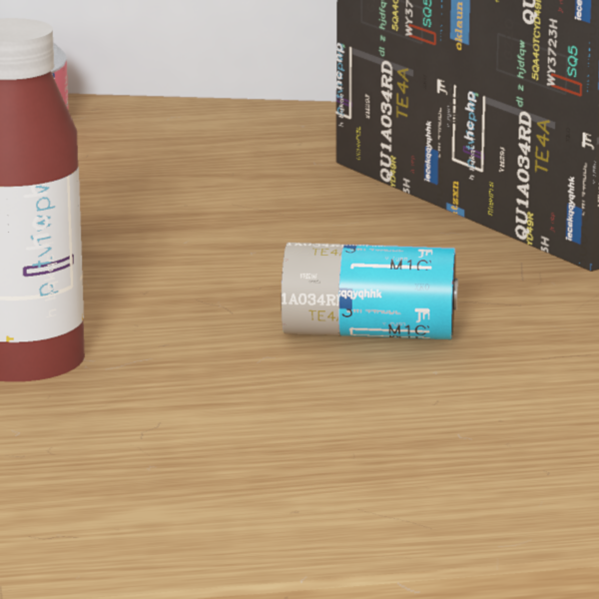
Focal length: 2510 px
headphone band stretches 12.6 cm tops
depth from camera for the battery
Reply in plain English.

The distance between the lens and the battery is 89 cm.

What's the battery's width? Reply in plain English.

In reality, the battery is 3.2 cm wide.

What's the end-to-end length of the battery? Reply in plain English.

Along its longest axis, the battery measures 6.3 cm.

